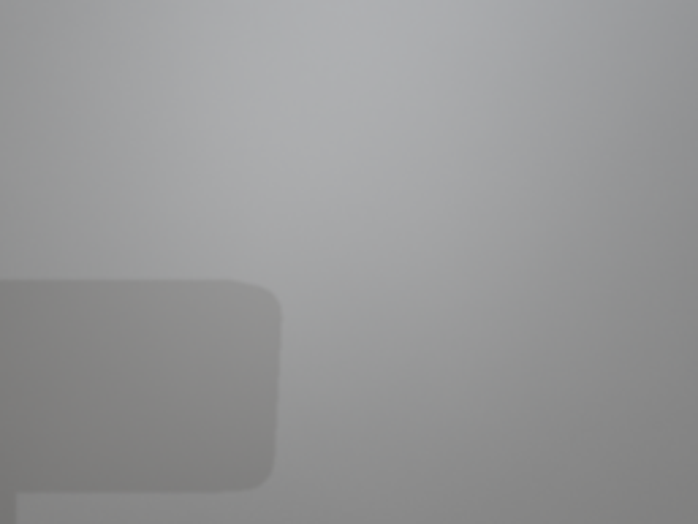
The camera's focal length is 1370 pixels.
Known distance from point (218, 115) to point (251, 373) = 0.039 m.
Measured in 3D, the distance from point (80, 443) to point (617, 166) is 0.09 m.
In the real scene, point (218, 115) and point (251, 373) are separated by 0.039 m, point to point.
